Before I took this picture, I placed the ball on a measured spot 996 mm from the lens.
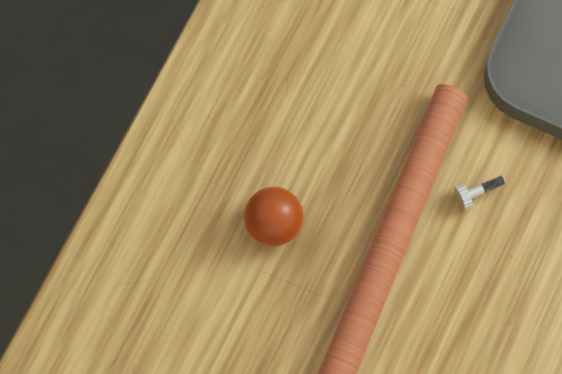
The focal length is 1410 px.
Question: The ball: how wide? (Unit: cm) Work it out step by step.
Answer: Depth = 99.6 cm, as given
Opposite edges: (243, 216), (303, 216)
Span in pixels = 303 - 243 = 60 px
Actual span = depth × span in pixels / focal length = 99.6 × 60 / 1410 = 4.2 cm
